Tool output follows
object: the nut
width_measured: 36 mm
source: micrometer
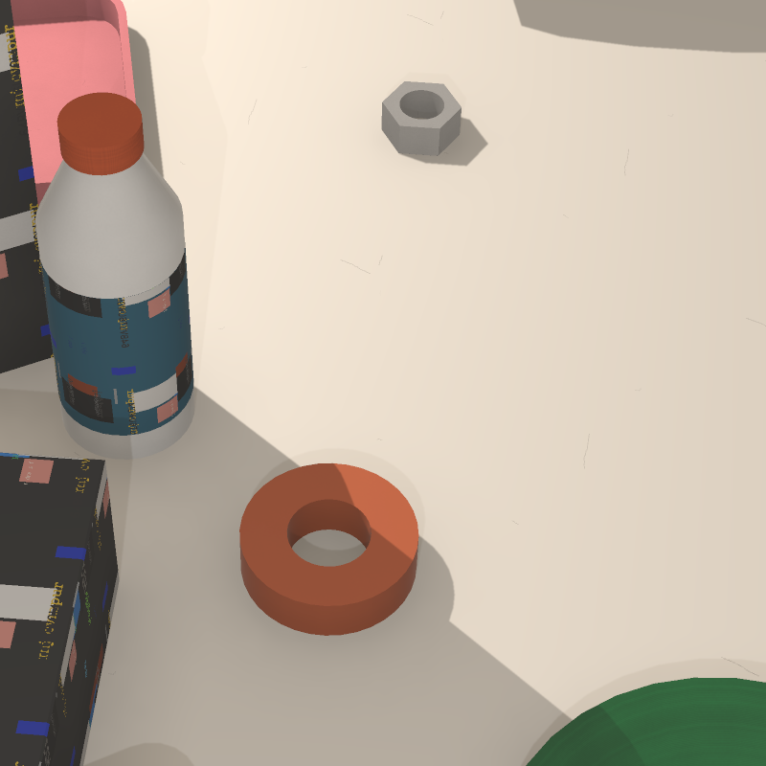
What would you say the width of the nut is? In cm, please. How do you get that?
Actual size ≈ 3.6 cm (from the question)
No estimate is needed, so the answer is 3.6 cm.
